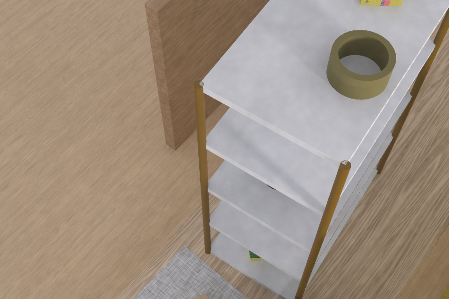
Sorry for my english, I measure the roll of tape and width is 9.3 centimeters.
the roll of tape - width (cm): 9.3
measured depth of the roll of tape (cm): 97.9
